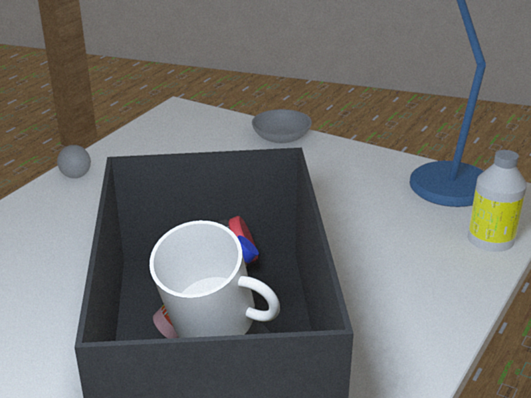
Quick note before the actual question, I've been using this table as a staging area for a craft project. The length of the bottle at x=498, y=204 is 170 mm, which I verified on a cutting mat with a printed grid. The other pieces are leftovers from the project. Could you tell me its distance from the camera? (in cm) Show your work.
True span = 17.0 cm, as given
Endpoints: (488, 250), (508, 150)
Span in pixels = sqrt((508 - 488)^2 + (250 - 150)^2) = 102 px
Focal length: about 780 px
Depth = focal length * true span / span in pixels = 780 * 17.0 / 102 = 130.0 cm
